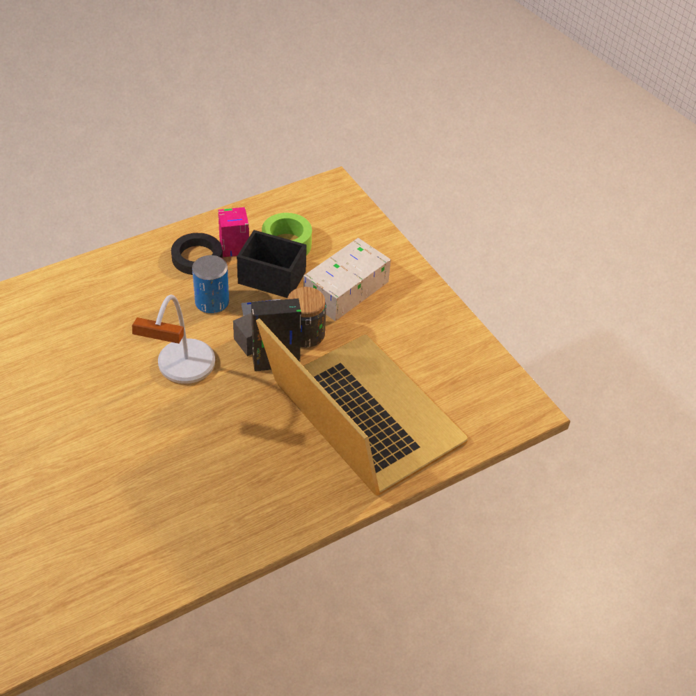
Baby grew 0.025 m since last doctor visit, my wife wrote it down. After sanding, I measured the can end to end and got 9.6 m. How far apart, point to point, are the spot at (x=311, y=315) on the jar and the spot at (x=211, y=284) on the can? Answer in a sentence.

That's roughly 0.23 m.

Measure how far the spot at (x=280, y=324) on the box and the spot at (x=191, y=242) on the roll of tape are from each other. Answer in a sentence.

It comes to 0.44 m.

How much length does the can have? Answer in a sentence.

9.6 m can't be right. It looks like about 0.12 m.

